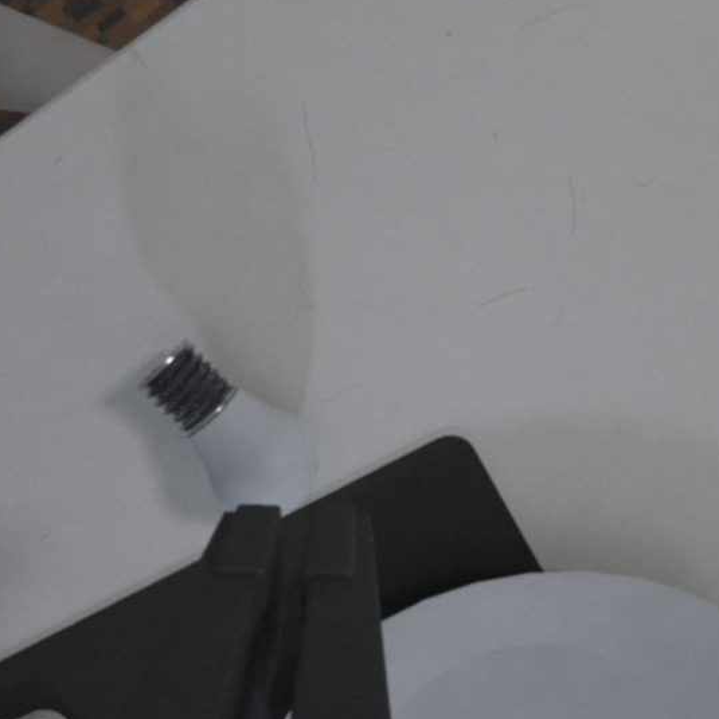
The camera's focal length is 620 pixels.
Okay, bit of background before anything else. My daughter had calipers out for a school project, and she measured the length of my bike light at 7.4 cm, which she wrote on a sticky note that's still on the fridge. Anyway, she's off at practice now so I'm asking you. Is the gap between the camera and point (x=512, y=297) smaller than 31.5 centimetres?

Yes

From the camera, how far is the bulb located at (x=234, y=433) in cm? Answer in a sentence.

I'd estimate 21.4 centimetres.

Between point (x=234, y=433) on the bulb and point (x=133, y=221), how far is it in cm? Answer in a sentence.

They're about 8.6 centimetres apart.

